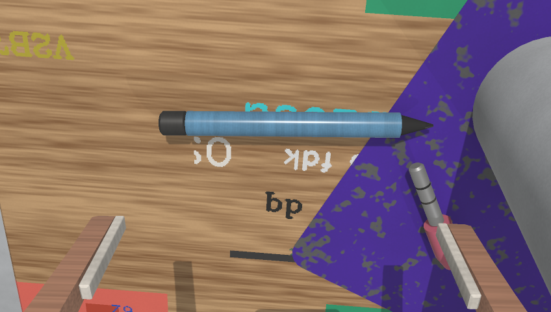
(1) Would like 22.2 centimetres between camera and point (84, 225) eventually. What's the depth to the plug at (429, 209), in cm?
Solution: 20.7 centimetres
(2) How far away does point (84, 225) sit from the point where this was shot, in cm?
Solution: 23 centimetres
